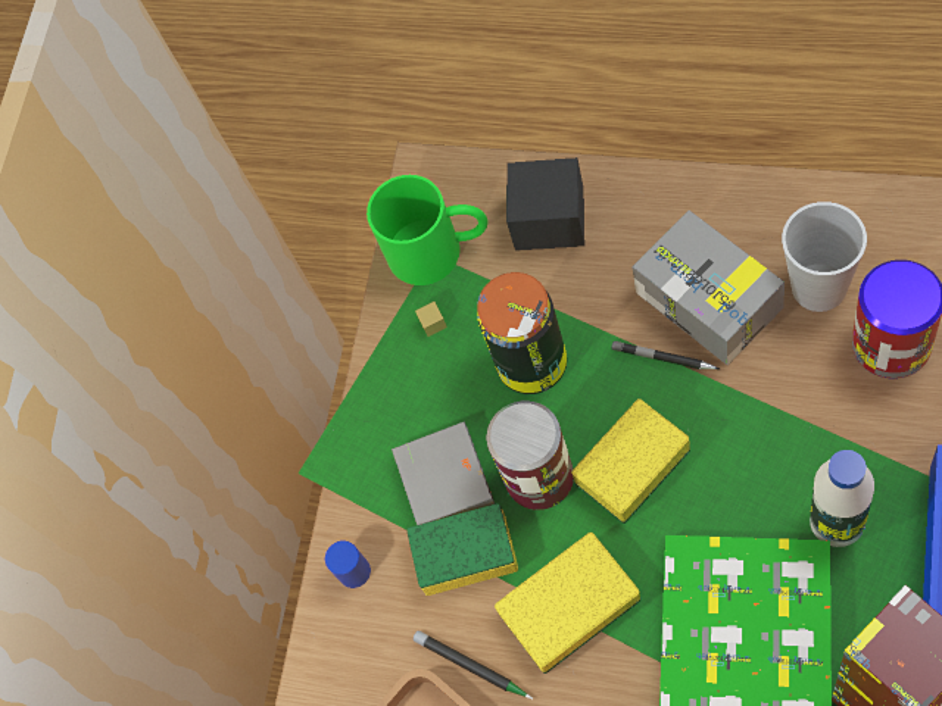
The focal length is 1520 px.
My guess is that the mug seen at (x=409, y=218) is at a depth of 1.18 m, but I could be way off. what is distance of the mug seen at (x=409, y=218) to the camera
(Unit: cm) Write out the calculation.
Actual span ≈ 10.9 cm
Edge pixels: (375, 190), (457, 258)
Span in the image = √((457 - 375)² + (258 - 190)²) = 107 px
Depth = focal length · actual span / span in the image = 1520 · 10.9 / 107 = 154.8 cm
